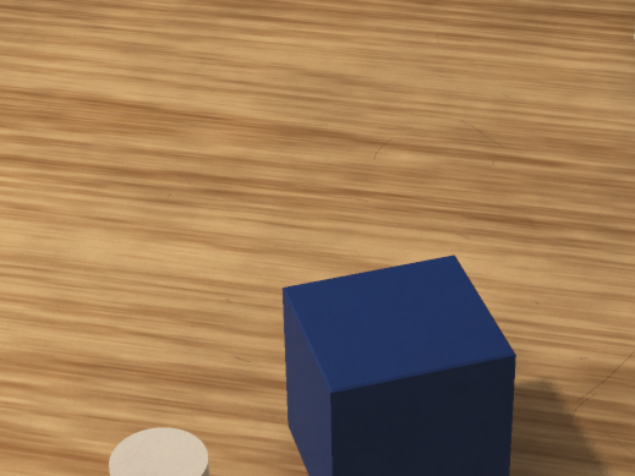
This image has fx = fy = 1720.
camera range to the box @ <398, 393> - 23 in.
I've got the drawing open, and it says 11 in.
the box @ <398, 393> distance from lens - 11 in.
